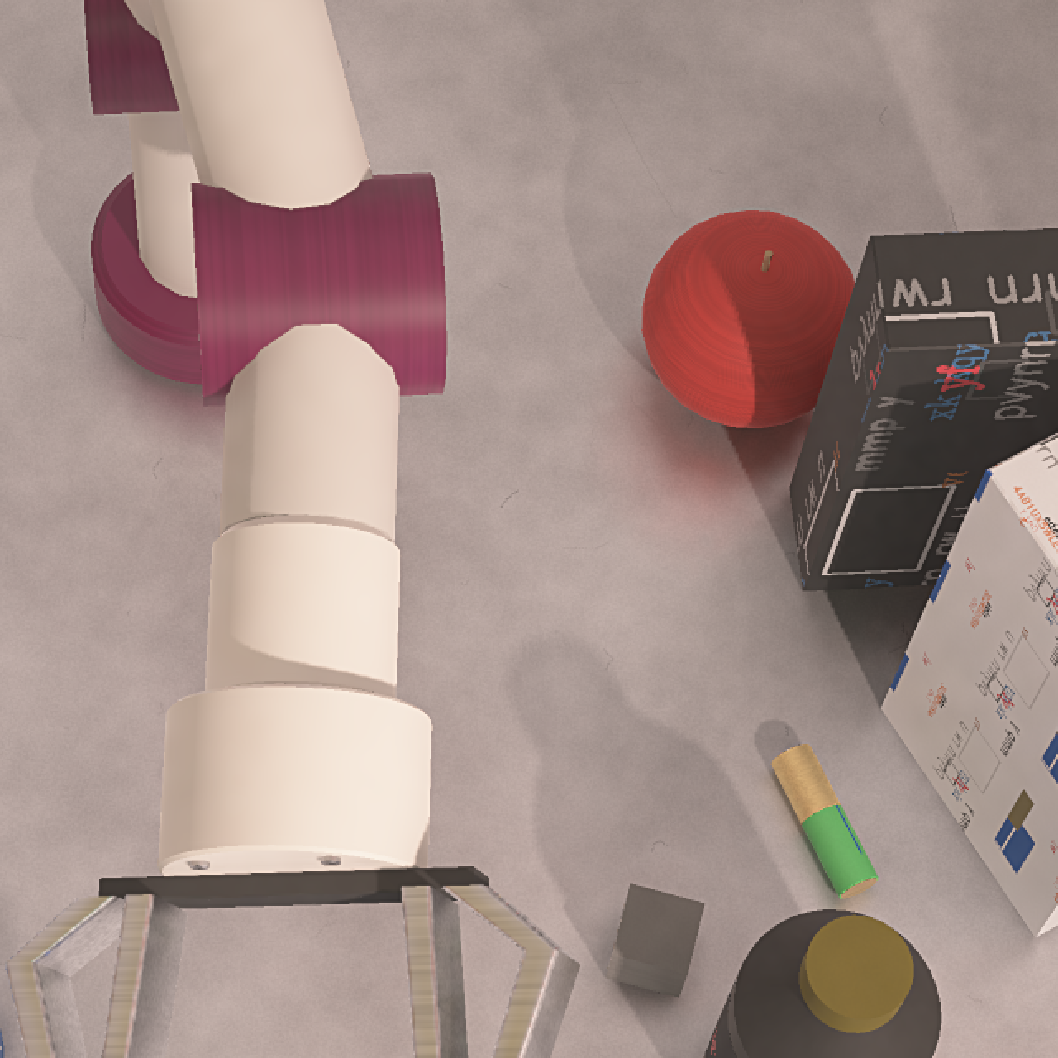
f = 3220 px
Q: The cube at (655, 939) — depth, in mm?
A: Roughly 1003 mm from the viewpoint.
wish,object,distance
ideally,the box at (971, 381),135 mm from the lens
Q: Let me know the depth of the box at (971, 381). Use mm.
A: That's 951 mm.
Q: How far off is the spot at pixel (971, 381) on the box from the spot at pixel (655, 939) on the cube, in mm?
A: About 201 mm, straight-line.
